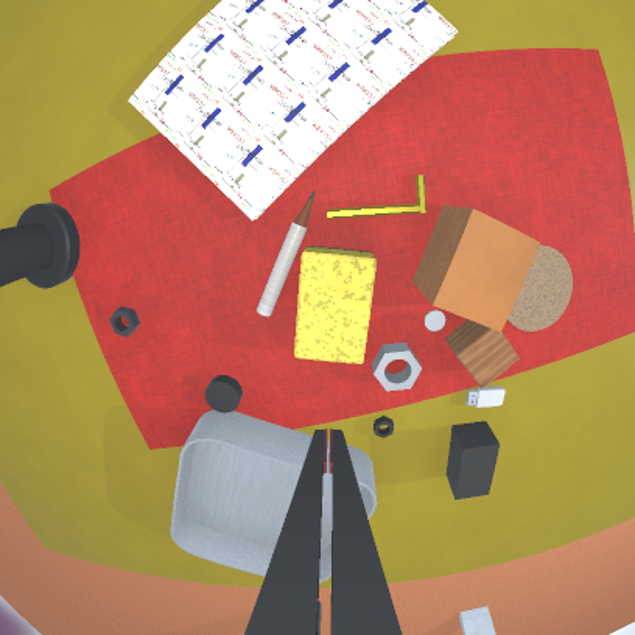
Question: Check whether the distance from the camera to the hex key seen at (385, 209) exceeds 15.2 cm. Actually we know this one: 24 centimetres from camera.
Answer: Yes

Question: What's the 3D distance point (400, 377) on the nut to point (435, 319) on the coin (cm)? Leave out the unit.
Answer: 5

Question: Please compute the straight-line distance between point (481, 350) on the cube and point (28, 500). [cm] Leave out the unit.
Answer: 59.5

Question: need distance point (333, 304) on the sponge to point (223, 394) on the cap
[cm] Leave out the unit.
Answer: 11.8

